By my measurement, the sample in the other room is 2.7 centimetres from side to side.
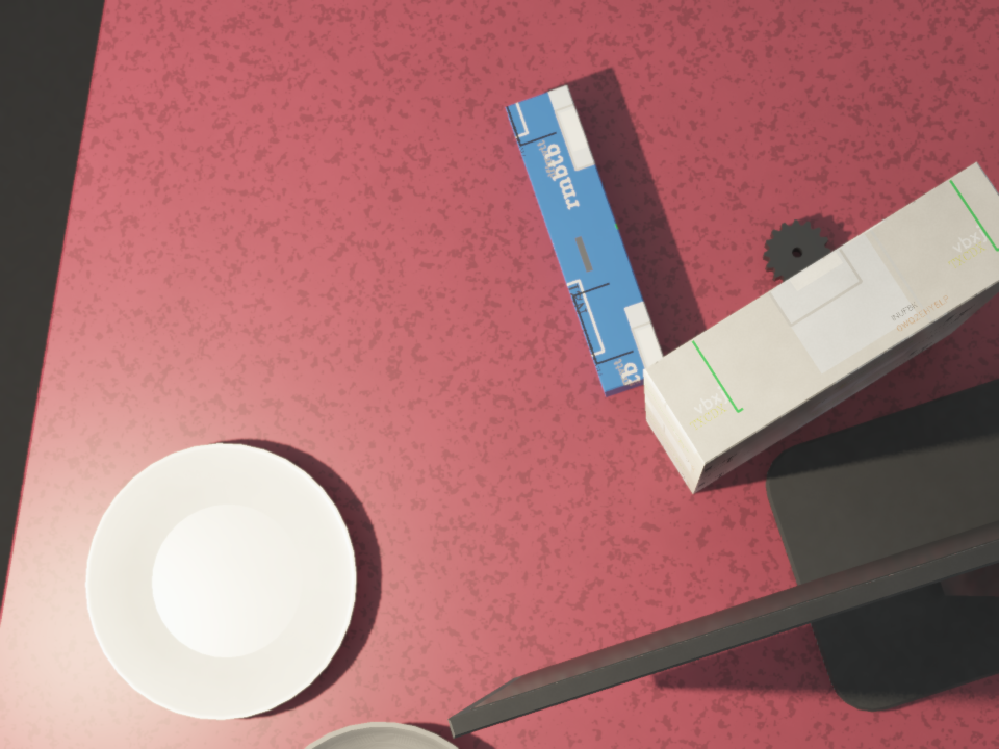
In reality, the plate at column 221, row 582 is 17 centimetres wide.
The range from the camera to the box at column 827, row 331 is 92.1 centimetres.
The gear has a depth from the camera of 119.8 centimetres.
